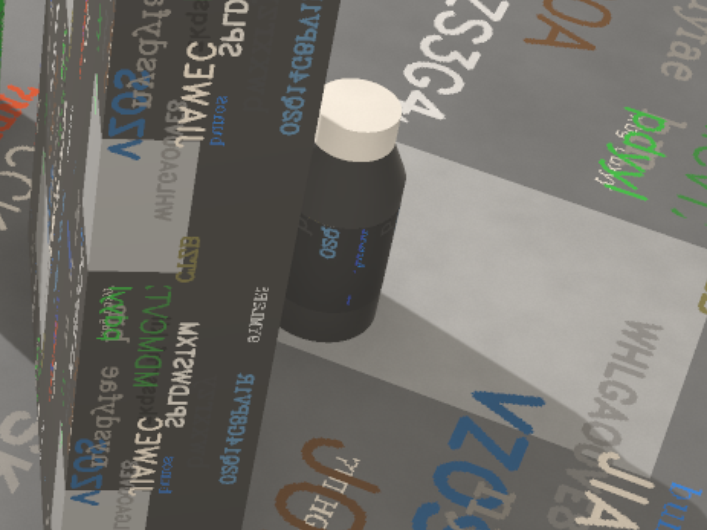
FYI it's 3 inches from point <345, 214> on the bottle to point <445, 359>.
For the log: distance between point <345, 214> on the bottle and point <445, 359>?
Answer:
3 inches
